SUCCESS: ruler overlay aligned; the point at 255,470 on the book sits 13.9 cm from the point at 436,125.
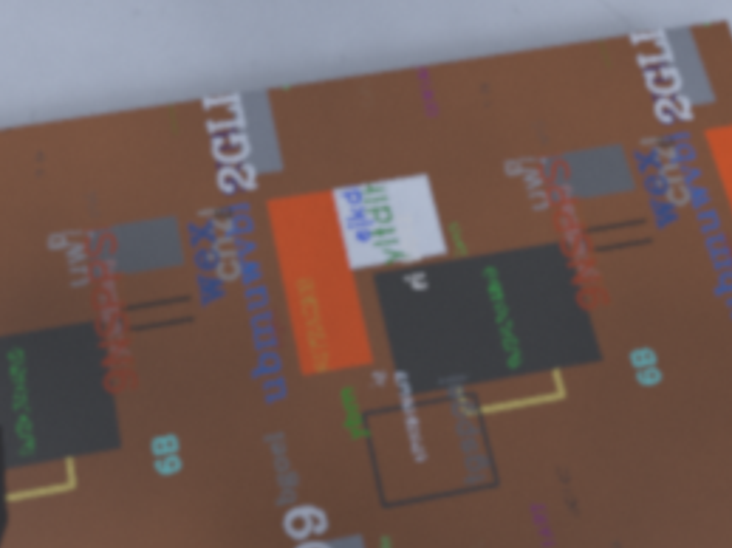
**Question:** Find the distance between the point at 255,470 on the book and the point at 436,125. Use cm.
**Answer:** No need to estimate: it's 13.9 cm.

